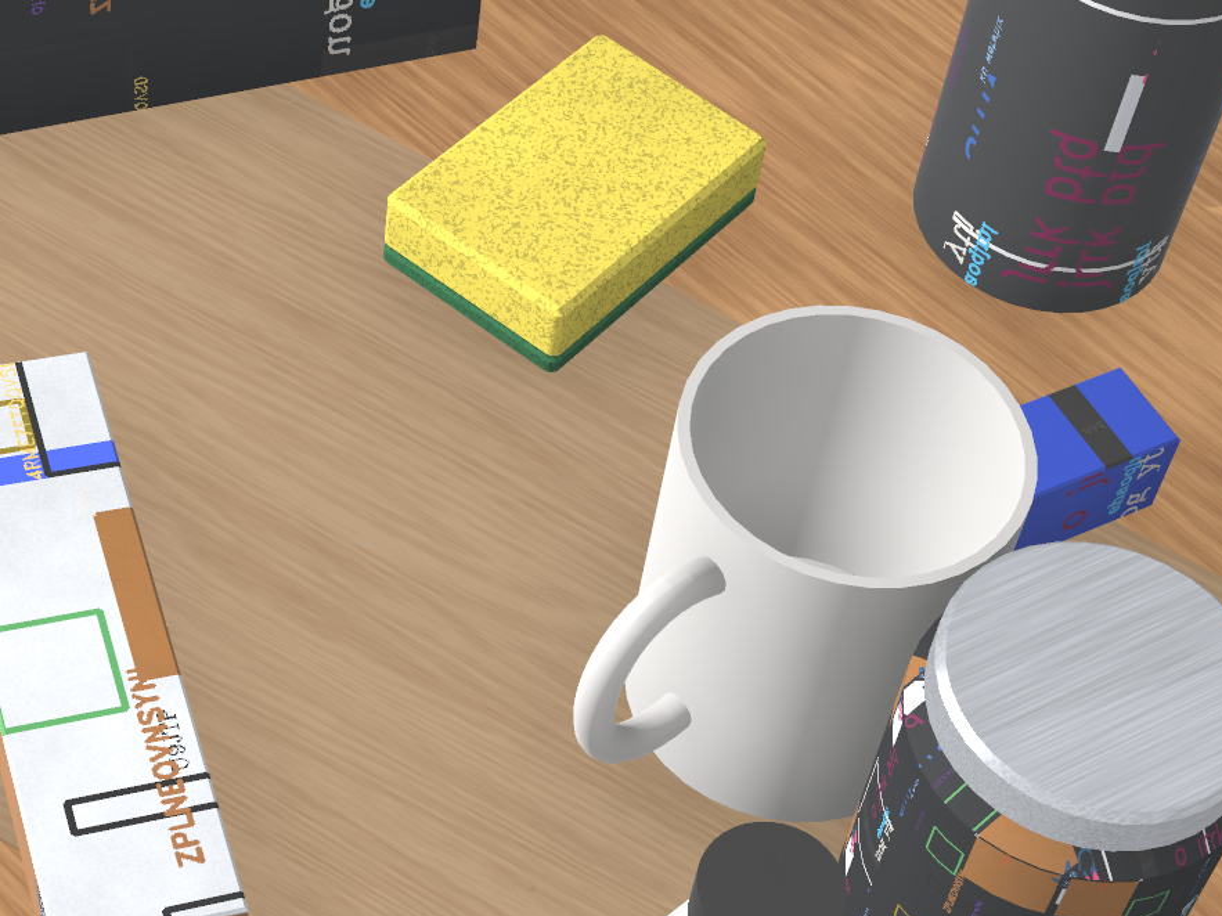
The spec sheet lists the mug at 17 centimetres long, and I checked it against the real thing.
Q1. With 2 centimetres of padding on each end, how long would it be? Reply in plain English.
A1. It works out to 21 centimetres.

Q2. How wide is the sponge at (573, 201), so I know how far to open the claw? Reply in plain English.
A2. 8.8 centimetres

